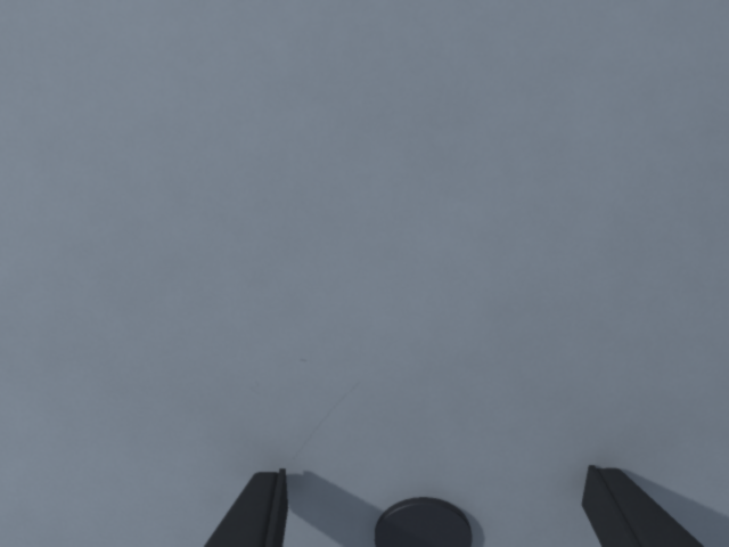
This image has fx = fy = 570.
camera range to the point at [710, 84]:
3.4 inches.
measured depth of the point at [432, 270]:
3.8 inches.
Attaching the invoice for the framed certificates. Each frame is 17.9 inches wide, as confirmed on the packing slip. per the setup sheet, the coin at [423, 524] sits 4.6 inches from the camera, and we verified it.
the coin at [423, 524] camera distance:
4.6 inches.
